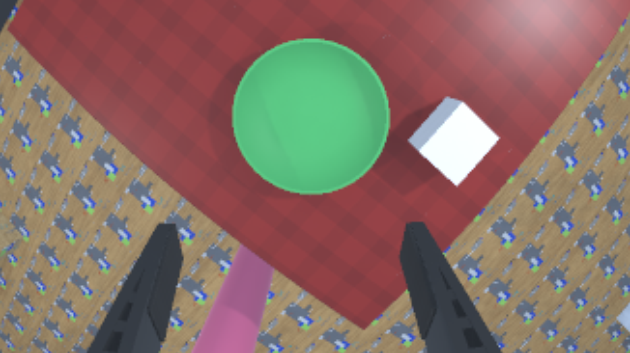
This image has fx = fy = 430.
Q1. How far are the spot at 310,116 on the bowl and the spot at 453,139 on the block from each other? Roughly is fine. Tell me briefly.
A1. approx 14 cm

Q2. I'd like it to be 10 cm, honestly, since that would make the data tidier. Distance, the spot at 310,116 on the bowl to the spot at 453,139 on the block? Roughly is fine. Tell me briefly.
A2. Close to 14 cm.

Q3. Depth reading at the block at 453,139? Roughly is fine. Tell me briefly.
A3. About 37 cm from the camera.

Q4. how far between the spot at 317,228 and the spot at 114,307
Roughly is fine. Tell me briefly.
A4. Just about 36 cm.

